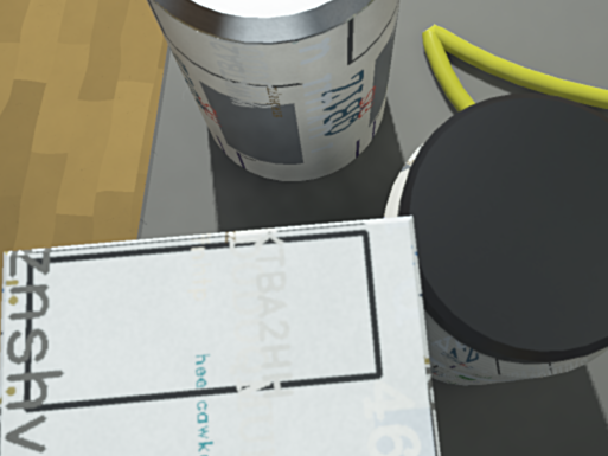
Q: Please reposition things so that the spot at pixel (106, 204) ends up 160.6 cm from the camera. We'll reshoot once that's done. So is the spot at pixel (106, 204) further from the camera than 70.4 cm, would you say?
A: Yep
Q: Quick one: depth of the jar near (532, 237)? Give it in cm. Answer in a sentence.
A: Seen from the camera, the jar near (532, 237) lies at a depth of 16.6 cm.
